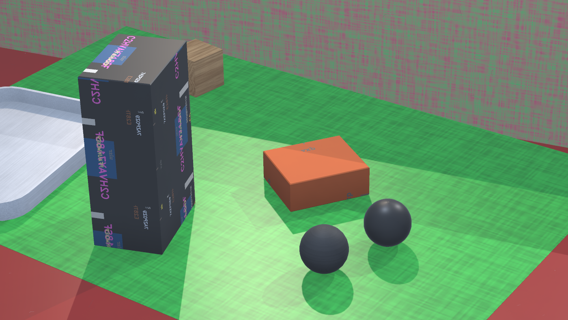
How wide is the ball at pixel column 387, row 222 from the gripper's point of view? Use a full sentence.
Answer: Measured across, the ball at pixel column 387, row 222 comes to 4.2cm.
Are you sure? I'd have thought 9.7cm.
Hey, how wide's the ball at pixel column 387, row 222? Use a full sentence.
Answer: Edge to edge, the ball at pixel column 387, row 222 spans 4.2cm.
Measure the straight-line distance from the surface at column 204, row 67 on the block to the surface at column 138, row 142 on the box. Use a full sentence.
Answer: A straight line from the surface at column 204, row 67 on the block to the surface at column 138, row 142 on the box would be 33.1cm long.
